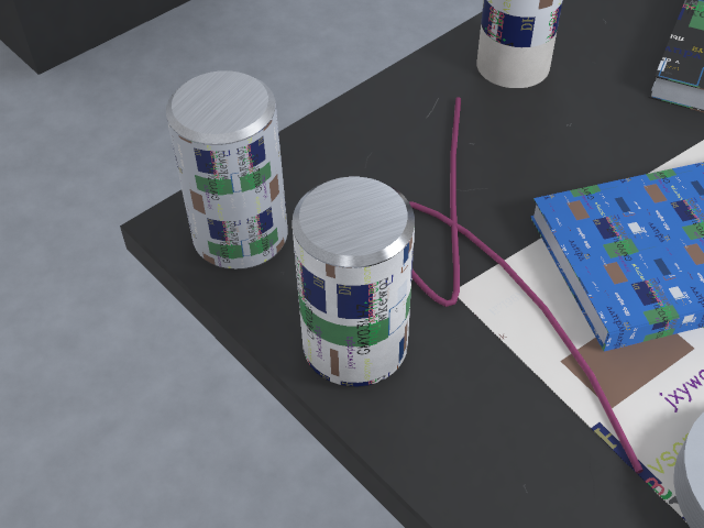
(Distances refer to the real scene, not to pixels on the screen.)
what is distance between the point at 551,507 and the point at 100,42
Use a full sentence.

The direct distance between the point at 551,507 and the point at 100,42 works out to 76.5 inches.

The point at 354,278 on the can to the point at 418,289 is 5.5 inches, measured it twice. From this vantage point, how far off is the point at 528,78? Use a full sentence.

The z-distance from the camera to the point at 528,78 is 29.5 inches.

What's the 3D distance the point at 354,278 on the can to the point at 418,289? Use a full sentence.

The point at 354,278 on the can and the point at 418,289 are 5.5 inches apart.

